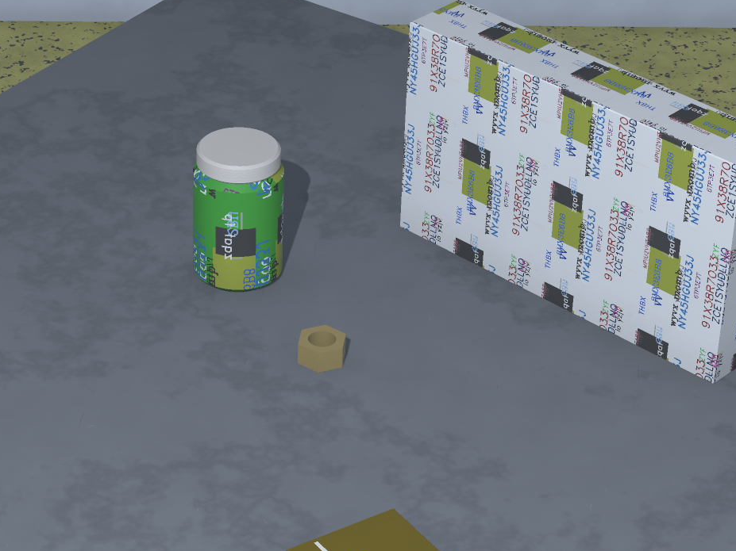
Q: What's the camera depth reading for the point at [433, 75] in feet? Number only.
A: 6
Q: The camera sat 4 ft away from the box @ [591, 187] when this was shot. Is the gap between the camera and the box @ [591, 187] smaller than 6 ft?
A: yes
